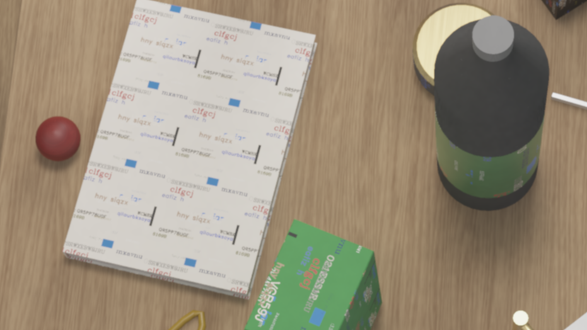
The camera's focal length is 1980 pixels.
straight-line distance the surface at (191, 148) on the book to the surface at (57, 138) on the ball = 0.12 metres
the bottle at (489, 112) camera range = 1.48 metres
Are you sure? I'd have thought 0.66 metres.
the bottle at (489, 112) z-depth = 1.48 metres
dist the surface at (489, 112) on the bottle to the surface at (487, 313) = 0.26 metres
